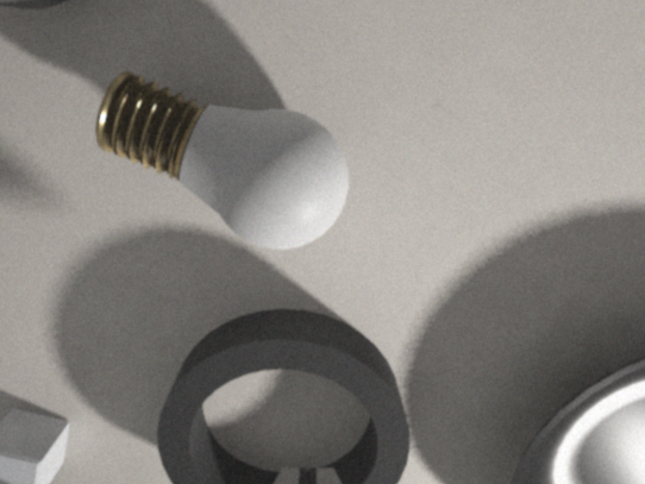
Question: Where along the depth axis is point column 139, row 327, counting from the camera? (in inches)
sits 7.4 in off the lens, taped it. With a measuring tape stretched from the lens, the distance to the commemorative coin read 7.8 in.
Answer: The distance from the camera to point column 139, row 327 is 7.4 in.

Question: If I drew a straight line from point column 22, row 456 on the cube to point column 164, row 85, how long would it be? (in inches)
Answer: Straight-line distance, point column 22, row 456 on the cube to point column 164, row 85: 6.2 in.

